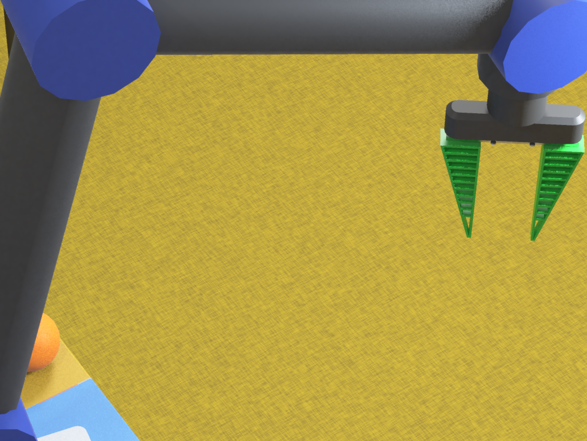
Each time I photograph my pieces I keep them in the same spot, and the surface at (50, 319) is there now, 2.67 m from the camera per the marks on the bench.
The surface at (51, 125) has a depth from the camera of 1.98 m.
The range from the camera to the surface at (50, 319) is 2.67 m.
